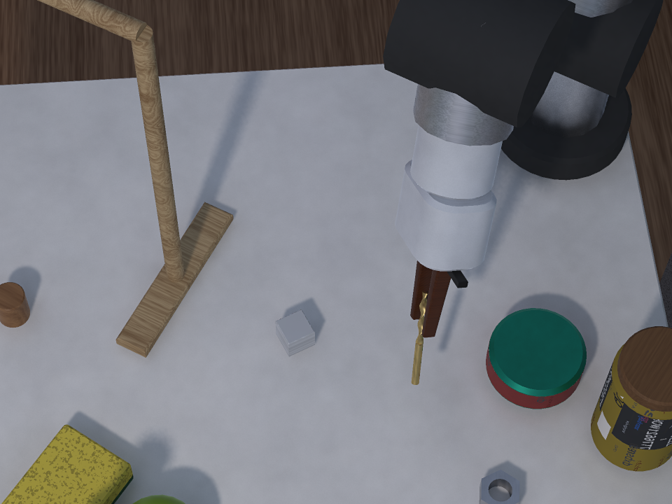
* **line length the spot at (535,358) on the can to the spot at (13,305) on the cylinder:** 45.6 centimetres
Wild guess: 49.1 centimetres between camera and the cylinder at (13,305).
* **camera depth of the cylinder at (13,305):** 141.7 centimetres
